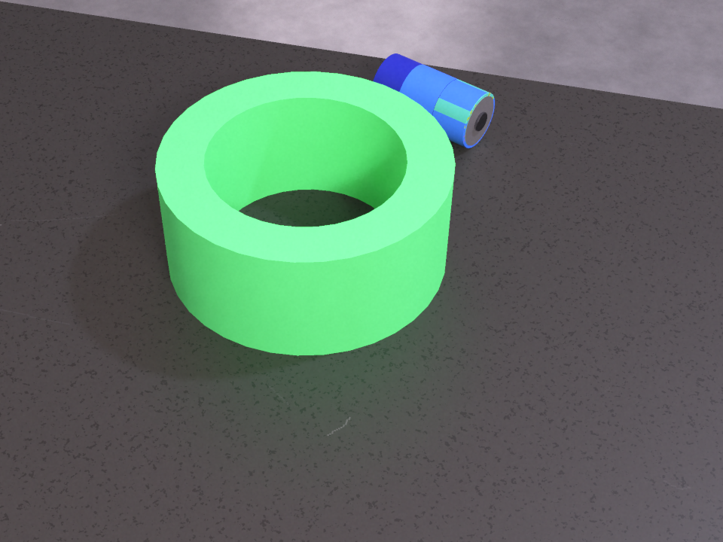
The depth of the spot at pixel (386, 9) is 184 centimetres.
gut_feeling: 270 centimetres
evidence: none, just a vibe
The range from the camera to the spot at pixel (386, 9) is 184 centimetres.
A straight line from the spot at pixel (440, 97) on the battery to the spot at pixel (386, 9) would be 138 centimetres long.
